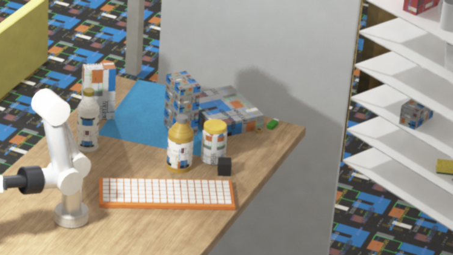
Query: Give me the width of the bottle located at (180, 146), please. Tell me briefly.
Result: I'd say 0.07 meters.
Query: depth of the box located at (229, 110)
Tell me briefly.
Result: Roughly 4.34 meters.
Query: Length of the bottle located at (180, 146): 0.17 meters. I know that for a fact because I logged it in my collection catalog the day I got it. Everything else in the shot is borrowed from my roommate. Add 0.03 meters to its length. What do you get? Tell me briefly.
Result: Going by the figure you gave, it's 0.2 meters.
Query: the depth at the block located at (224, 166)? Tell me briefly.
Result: The depth is 4.16 meters.
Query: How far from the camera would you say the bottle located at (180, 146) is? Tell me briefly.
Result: That's 4.13 meters.
